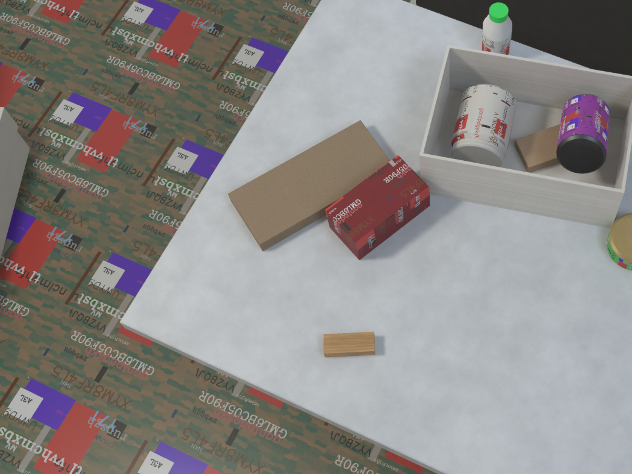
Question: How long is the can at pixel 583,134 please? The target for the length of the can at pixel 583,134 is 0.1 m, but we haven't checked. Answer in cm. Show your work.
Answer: Distance from the camera ≈ 147.6 cm
Edge pixels: (579, 173), (586, 94)
Size in the image = sqrt((586 - 579)^2 + (173 - 94)^2) = 79 px
Focal length ≈ 980 px
Real size = distance from the camera * size in the image / focal length = 147.6 * 79 / 980 = 11.9 cm
